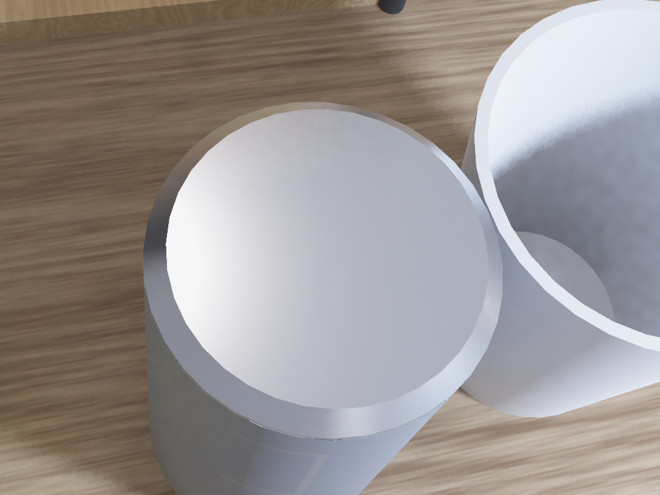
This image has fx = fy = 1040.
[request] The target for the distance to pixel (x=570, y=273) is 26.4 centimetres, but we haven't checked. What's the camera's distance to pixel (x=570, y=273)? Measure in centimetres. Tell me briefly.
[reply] Maybe 32.5cm.
